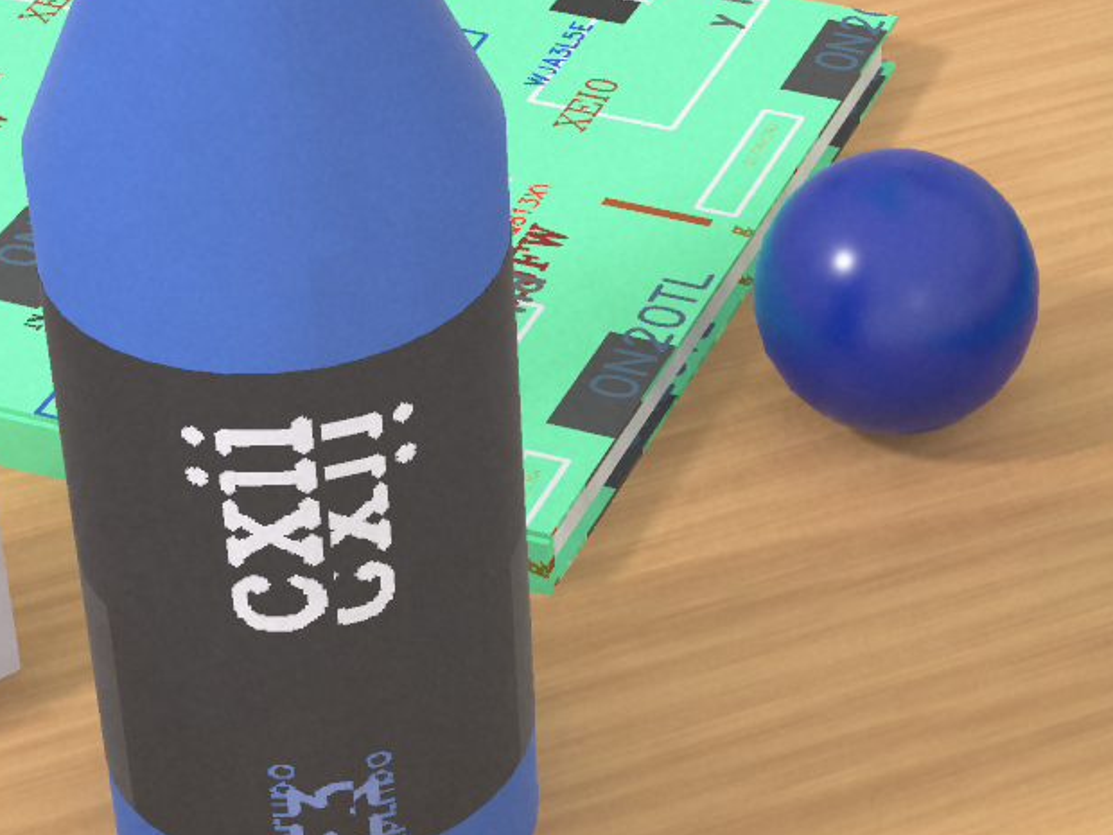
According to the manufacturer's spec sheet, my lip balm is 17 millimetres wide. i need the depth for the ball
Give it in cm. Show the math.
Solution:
Physical span ≈ 3.9 cm
Edge pixels: (754, 290), (1038, 290)
Span in the image = 1038 - 754 = 284 px
Focal length ≈ 3580 px
Distance = focal length * physical span / span in the image = 3580 * 3.9 / 284 = 49.2 cm
